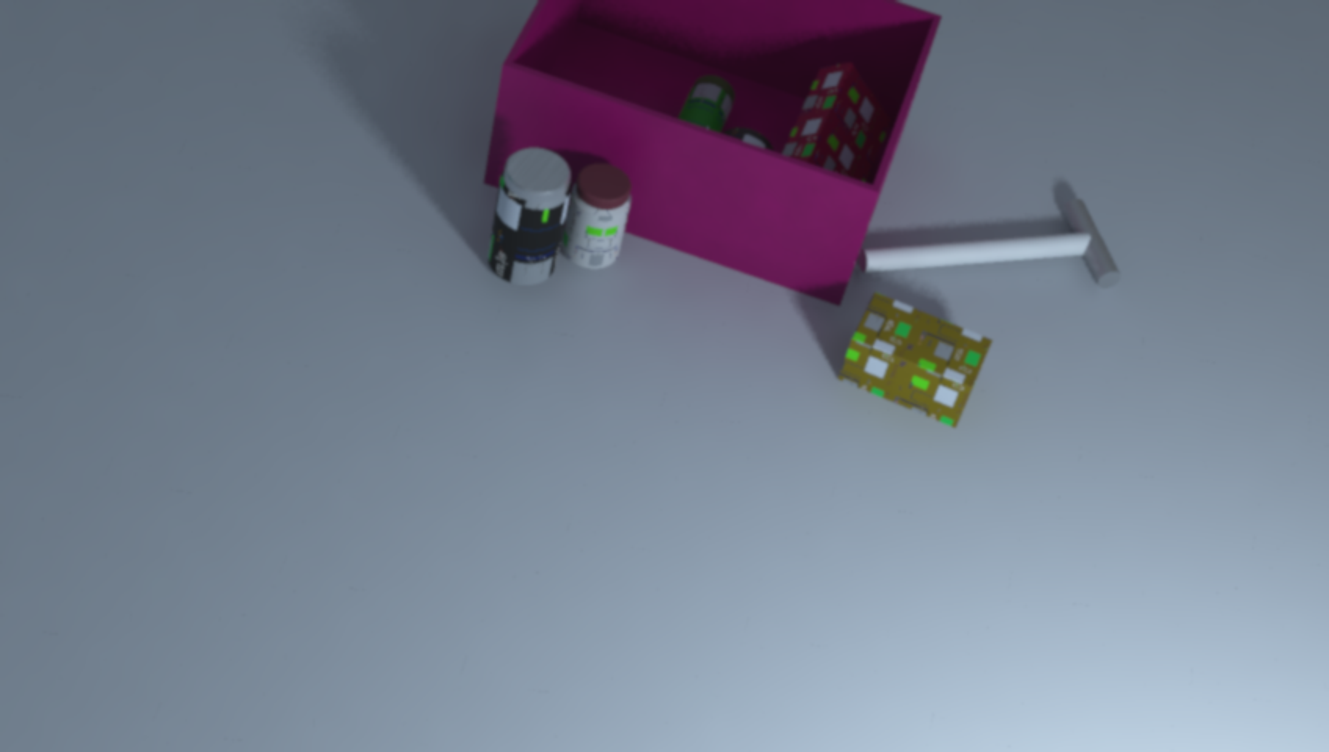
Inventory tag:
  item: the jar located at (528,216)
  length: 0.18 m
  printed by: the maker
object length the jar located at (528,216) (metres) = 0.18
